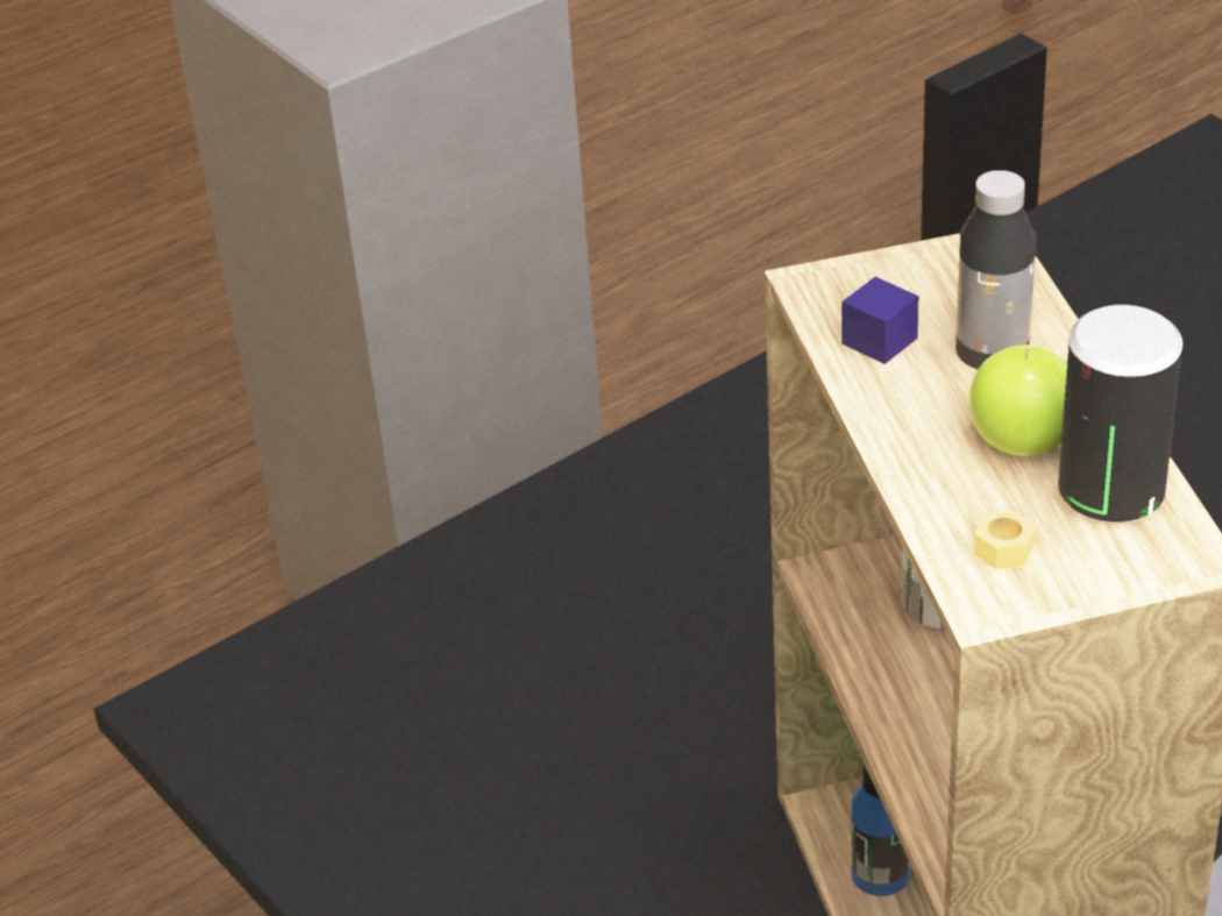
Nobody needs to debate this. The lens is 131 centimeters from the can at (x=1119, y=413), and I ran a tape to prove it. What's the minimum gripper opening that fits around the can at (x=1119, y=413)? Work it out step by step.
Depth = 131.0 cm (as stated)
Opposite edges: (1064, 409), (1173, 419)
Size in pixels = √((1173 − 1064)² + (419 − 409)²) = 109 px
Focal length ≈ 2490 px
Physical size = depth × size in pixels ÷ focal length = 131.0 × 109 ÷ 2490 = 5.7 cm
